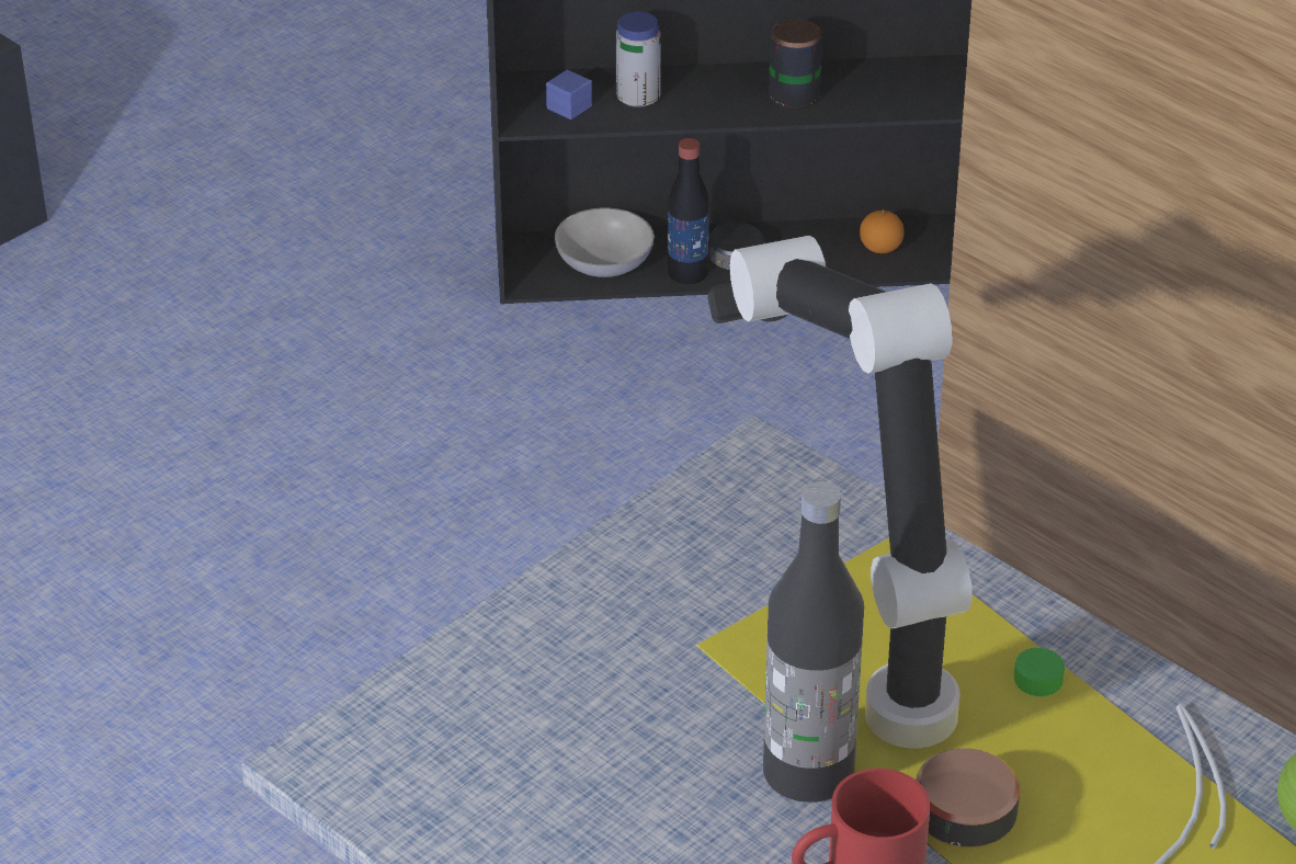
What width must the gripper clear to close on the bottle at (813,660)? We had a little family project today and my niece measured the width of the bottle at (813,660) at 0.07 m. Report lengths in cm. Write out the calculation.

Real size ≈ 7.0 cm (as stated)
Answer: 7.0 cm
